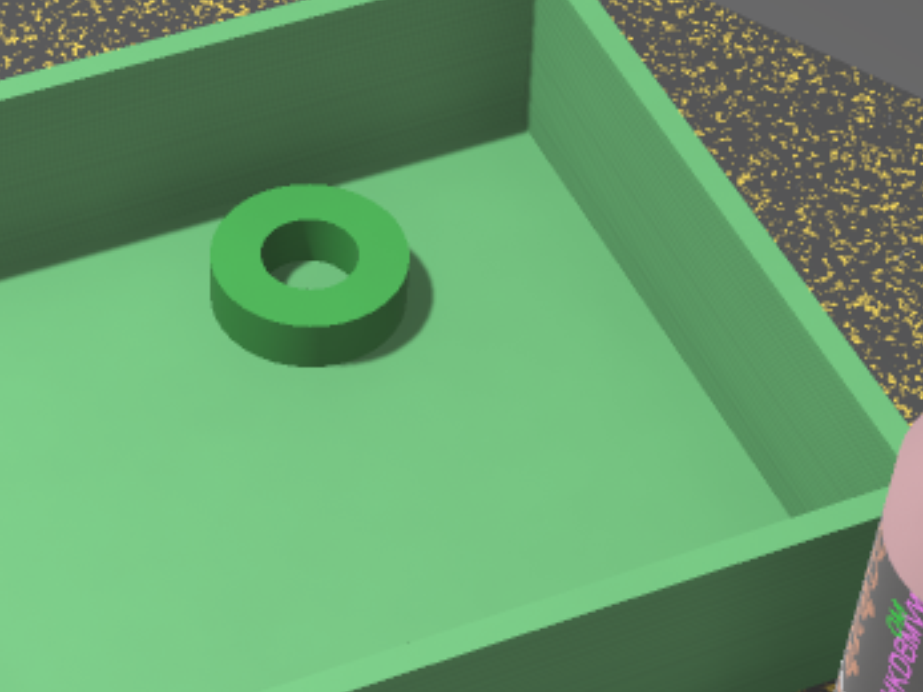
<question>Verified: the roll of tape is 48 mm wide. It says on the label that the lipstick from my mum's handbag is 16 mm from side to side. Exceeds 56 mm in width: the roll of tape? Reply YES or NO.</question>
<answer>NO</answer>
